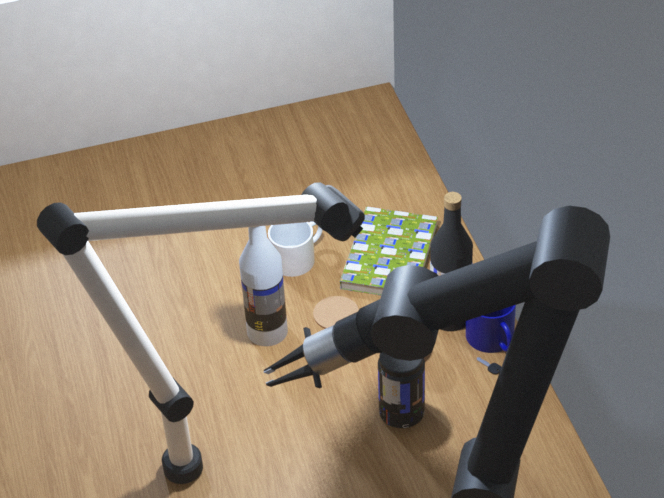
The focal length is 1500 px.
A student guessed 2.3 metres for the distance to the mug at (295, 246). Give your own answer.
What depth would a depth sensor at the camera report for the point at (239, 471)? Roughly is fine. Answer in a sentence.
In camera coordinates, the point at (239, 471) has a depth of 2.6 metres.
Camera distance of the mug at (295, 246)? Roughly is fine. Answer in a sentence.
The mug at (295, 246) is at a depth of 2.8 metres.
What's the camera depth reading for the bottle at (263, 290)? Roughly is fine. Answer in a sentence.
The distance from the camera to the bottle at (263, 290) is 2.7 metres.
